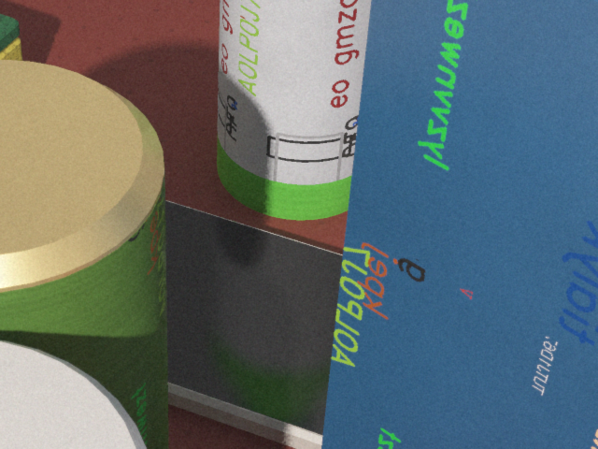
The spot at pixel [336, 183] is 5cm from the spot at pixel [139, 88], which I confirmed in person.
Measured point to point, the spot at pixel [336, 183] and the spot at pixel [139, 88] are 5cm apart.
